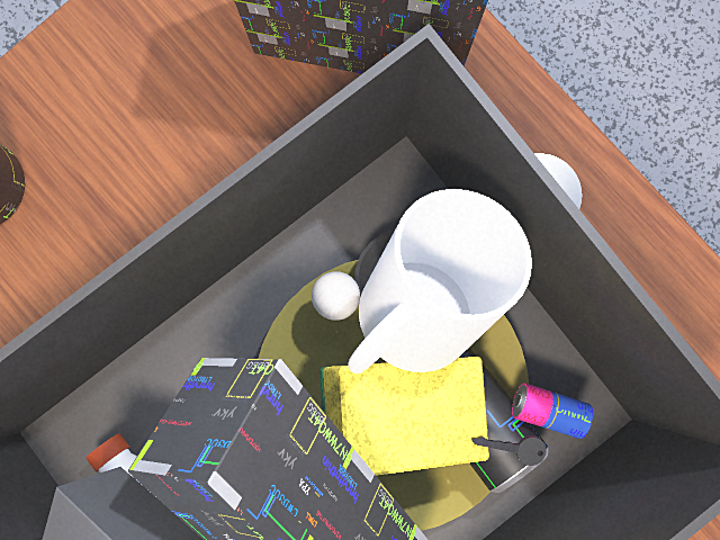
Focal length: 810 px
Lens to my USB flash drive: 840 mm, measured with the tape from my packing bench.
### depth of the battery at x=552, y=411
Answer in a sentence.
The camera is separated from the battery at x=552, y=411 by 562 mm.

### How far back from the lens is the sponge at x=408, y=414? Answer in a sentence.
Along the camera's viewing axis, the sponge at x=408, y=414 is 524 mm out.

